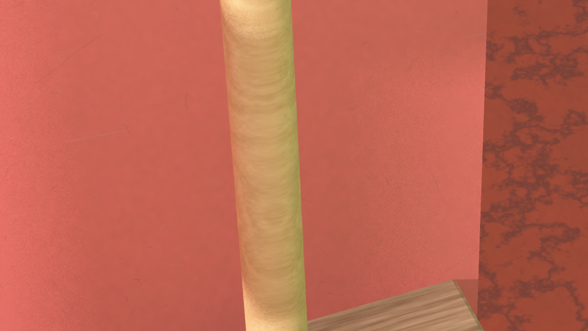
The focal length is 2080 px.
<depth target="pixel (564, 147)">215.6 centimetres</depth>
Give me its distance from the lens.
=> The camera is 215.6 centimetres from pixel (564, 147).
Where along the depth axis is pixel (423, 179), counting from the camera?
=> 81.9 centimetres from the camera.
